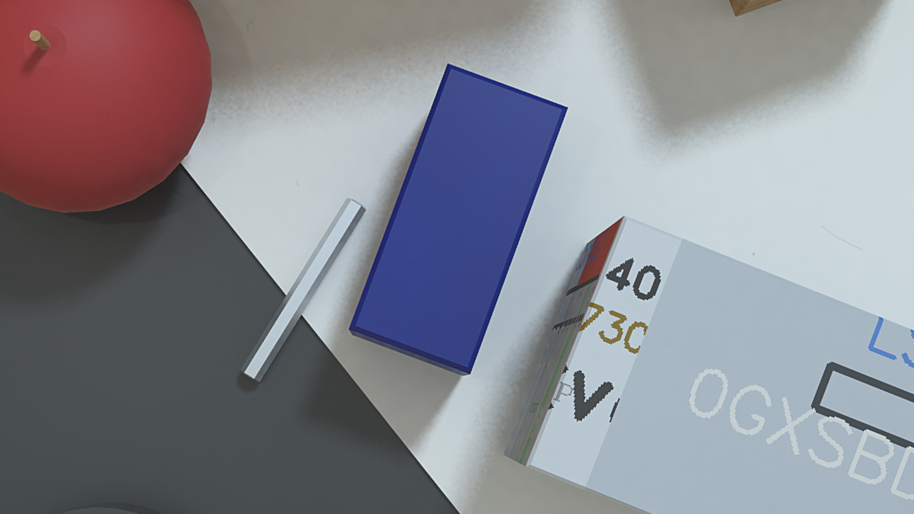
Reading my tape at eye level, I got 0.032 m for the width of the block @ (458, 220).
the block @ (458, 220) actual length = 0.072 m
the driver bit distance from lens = 0.427 m
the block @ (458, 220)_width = 0.032 m
